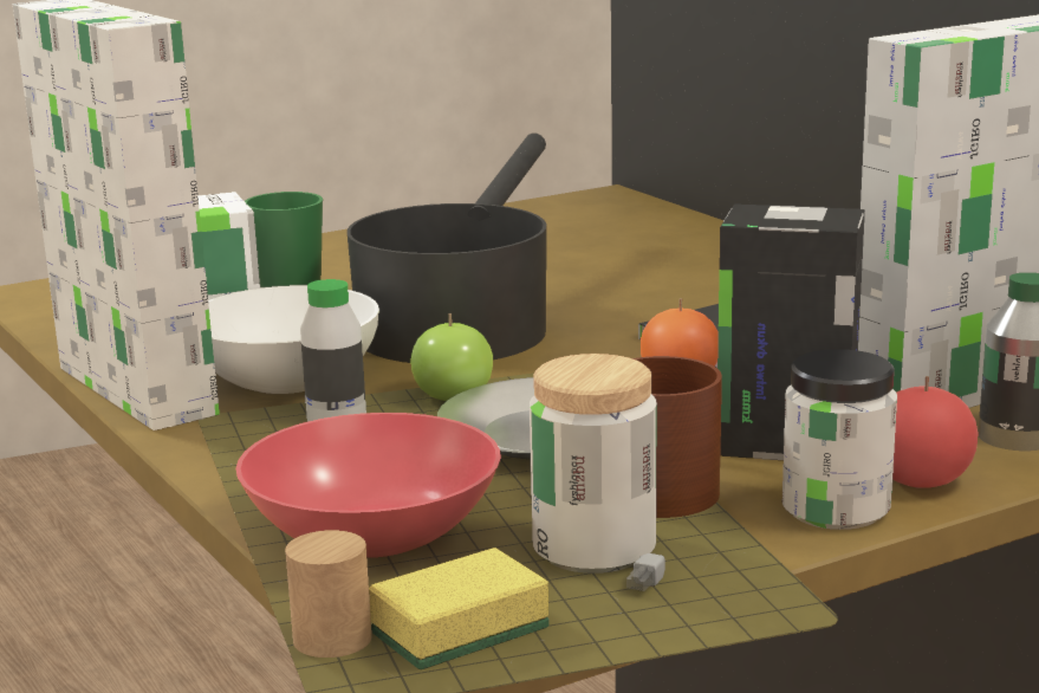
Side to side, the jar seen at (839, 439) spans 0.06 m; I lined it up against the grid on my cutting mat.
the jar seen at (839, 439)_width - 0.06 m
